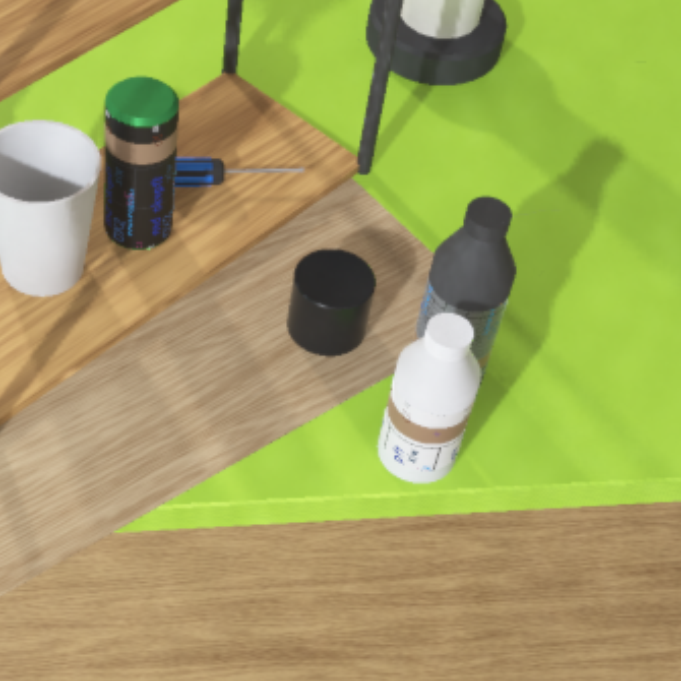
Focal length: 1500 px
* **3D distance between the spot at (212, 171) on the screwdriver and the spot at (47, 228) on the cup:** 18.9 centimetres
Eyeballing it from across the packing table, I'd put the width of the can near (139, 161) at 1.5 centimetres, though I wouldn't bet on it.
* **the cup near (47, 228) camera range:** 104.8 centimetres
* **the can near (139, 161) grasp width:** 5.2 centimetres
